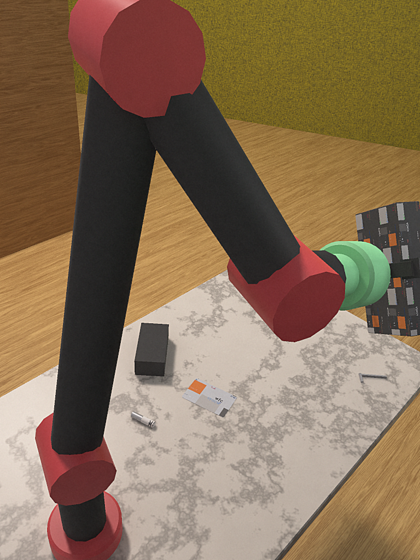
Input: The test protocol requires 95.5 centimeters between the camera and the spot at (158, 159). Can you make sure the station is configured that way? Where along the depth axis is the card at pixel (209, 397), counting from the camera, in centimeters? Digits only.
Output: 90.5
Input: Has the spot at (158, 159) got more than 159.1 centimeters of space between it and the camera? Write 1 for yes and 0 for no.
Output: 1
